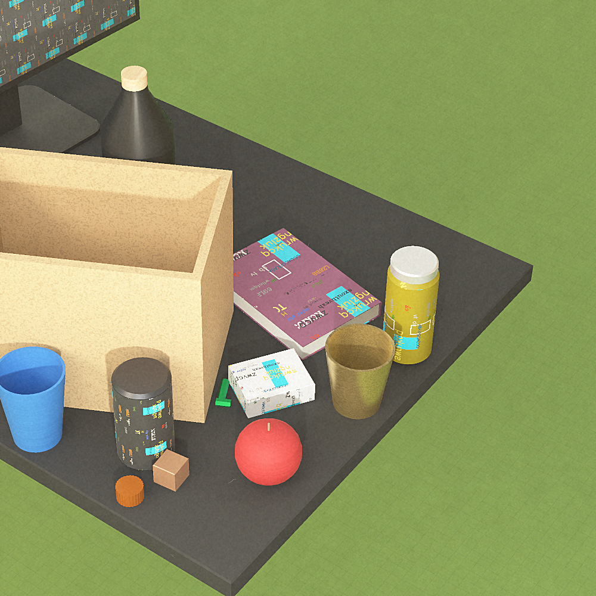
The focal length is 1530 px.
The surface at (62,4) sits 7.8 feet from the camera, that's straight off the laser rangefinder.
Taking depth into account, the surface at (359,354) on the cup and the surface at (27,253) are 1.6 feet apart.
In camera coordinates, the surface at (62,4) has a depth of 7.8 feet.
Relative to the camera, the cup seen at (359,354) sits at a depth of 6.6 feet.
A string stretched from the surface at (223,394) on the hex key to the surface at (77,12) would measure 2.5 feet.
